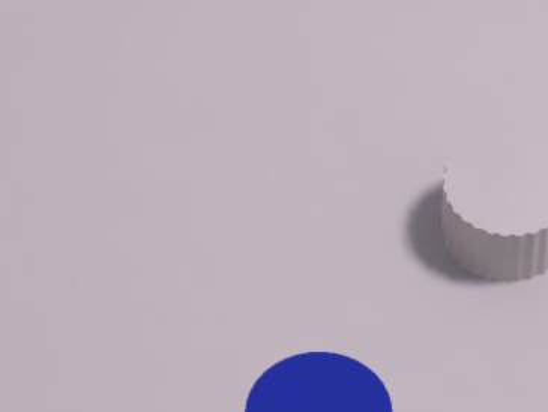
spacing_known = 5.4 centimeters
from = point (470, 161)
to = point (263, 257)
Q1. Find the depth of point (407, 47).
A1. The camera is 72.2 centimeters from point (407, 47).

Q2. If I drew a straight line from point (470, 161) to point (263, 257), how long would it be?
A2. 5.4 centimeters

